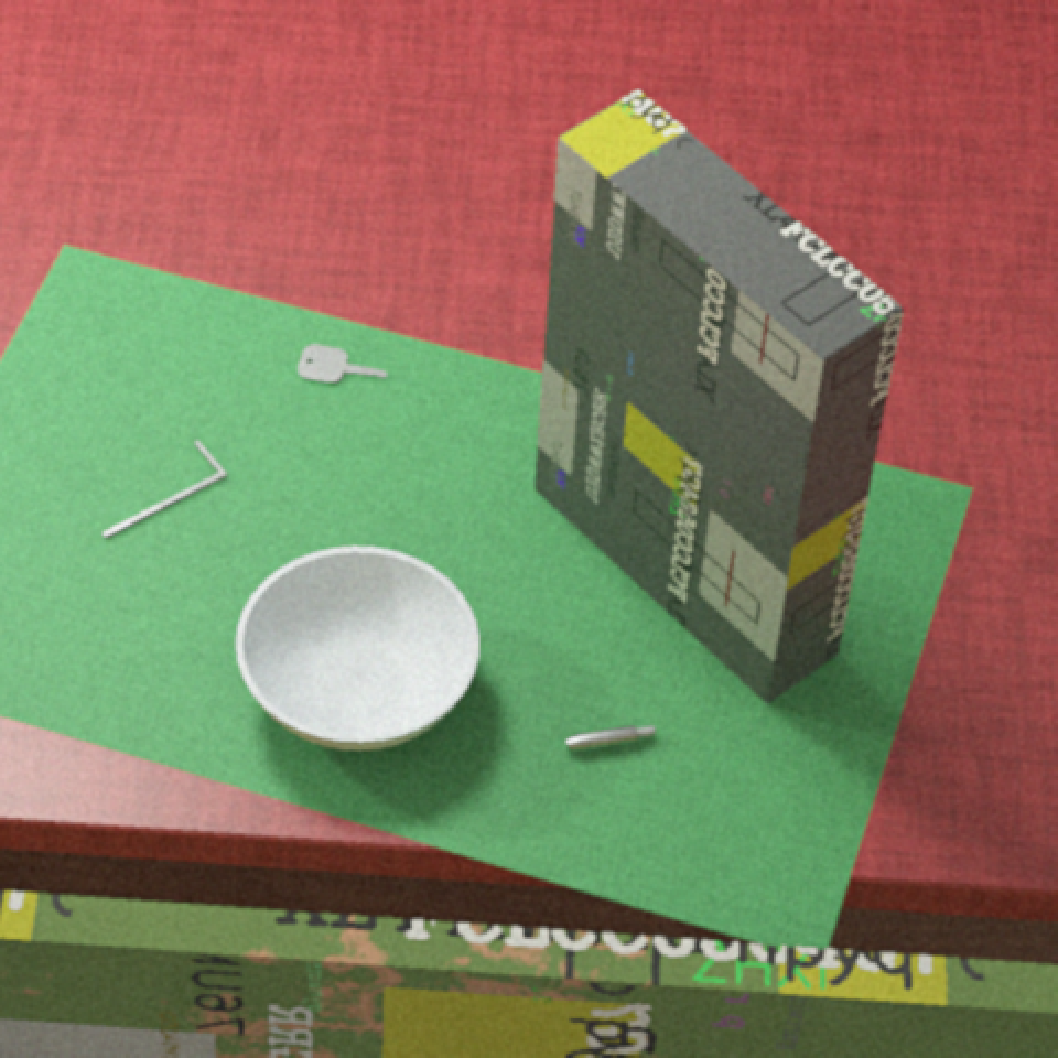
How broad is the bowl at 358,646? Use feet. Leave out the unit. 0.4
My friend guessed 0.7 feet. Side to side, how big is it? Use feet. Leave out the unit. 0.4
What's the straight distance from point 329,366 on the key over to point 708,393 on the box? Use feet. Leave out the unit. 1.1
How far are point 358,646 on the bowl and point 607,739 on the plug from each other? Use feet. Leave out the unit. 0.5
